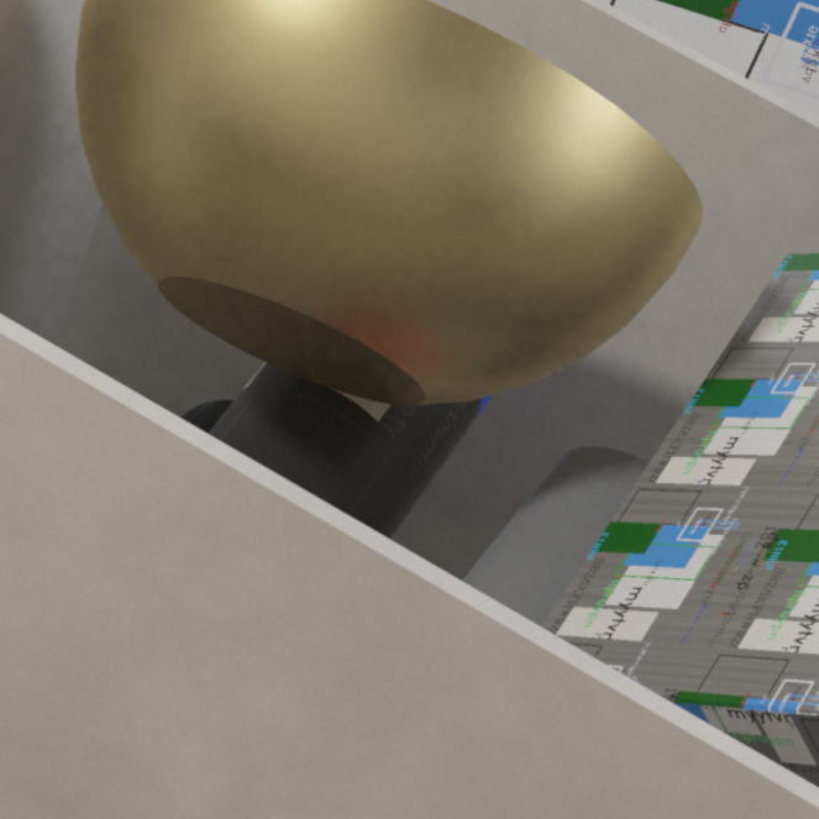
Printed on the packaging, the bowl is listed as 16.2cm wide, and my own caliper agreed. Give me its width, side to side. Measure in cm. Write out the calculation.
Physical span ≈ 16.2 cm, as given
No estimate is needed, so the answer is 16.2 cm.
